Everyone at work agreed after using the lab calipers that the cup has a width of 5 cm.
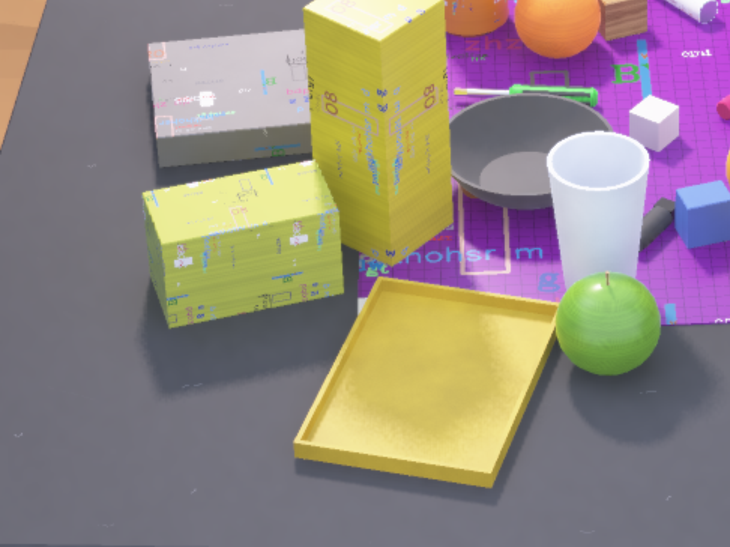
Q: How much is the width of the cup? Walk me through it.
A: Physical size ≈ 5.0 cm (from the question)
Answer: 5.0 cm
